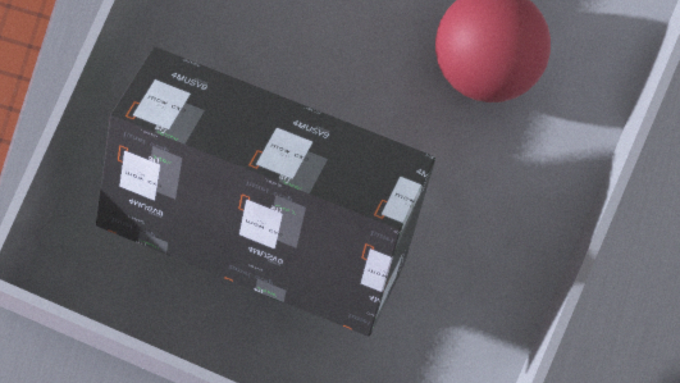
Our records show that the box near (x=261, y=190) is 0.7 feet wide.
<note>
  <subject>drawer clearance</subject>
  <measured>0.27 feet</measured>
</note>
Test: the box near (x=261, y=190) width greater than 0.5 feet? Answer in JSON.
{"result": true}
